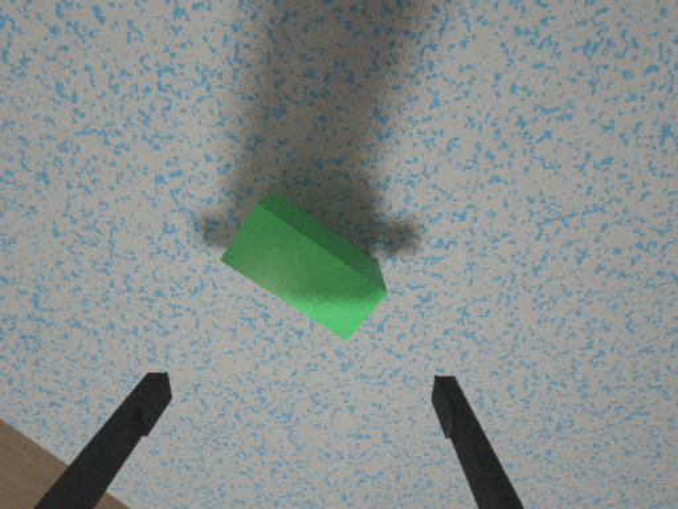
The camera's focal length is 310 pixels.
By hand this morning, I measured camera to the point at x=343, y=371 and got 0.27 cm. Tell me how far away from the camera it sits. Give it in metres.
0.27 cm can't be right. It looks like about 0.266 metres.

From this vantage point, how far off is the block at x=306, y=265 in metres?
0.183 metres

